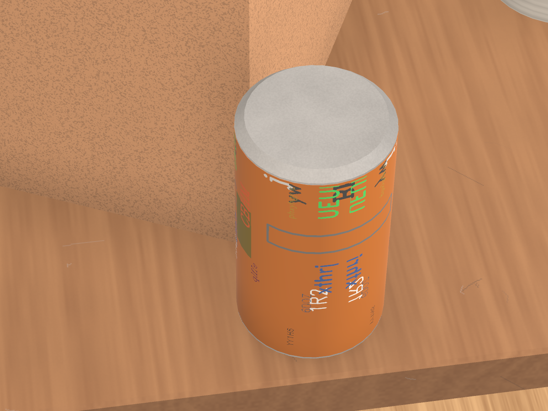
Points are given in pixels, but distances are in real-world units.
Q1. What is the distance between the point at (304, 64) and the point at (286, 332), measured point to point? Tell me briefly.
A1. About 15 cm.

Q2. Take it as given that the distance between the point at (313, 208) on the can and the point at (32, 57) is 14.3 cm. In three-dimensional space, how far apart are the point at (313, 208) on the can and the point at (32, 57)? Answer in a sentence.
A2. The answer is 14.3 cm.

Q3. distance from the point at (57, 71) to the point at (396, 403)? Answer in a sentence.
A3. It comes to 19.4 cm.

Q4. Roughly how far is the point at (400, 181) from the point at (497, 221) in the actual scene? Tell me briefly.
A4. Straight line: 4.7 cm.

